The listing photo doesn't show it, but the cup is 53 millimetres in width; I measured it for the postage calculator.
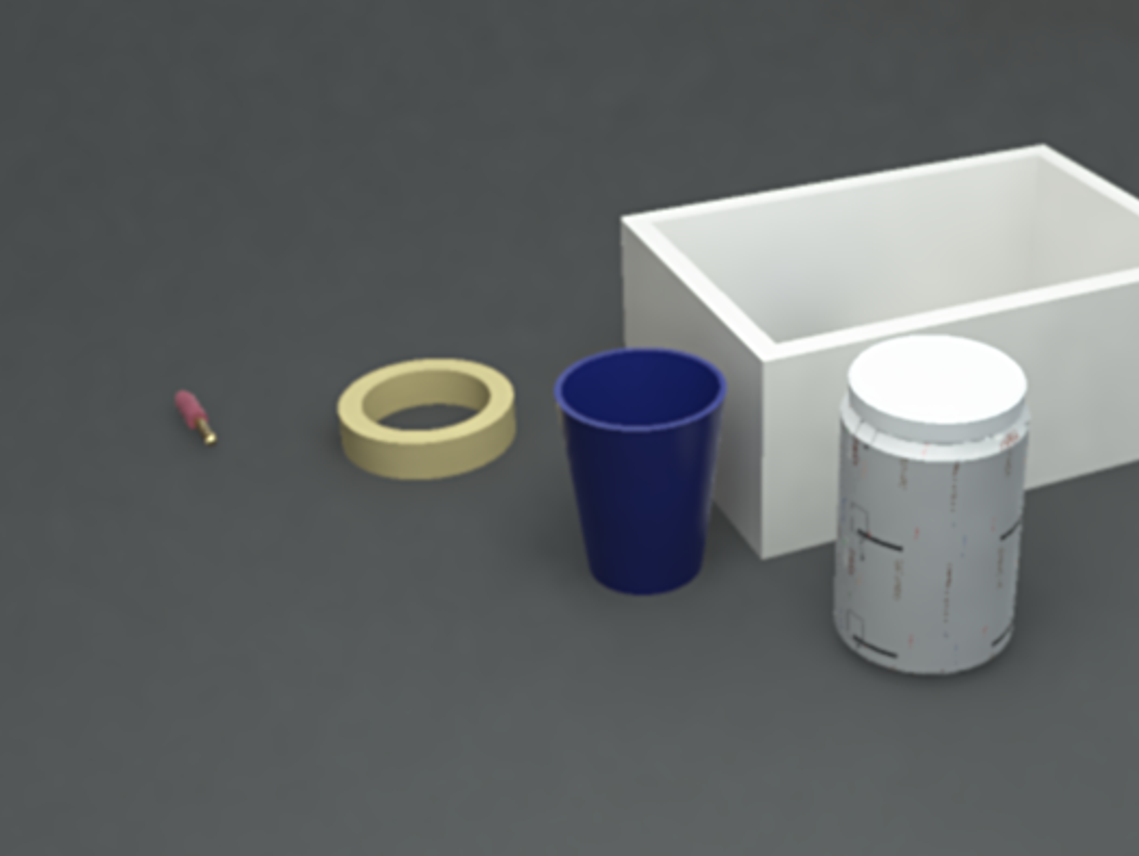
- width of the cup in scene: 53 millimetres
